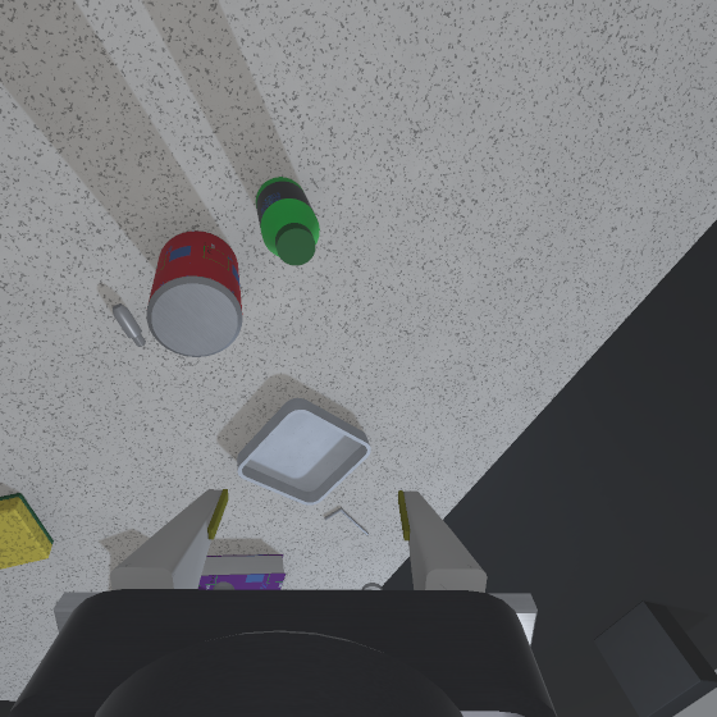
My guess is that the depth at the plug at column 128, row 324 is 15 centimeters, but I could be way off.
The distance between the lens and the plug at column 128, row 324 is 50 centimeters.
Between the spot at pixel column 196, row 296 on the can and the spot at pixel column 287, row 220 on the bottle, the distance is 9 centimeters.
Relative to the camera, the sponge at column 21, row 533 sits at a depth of 60 centimeters.
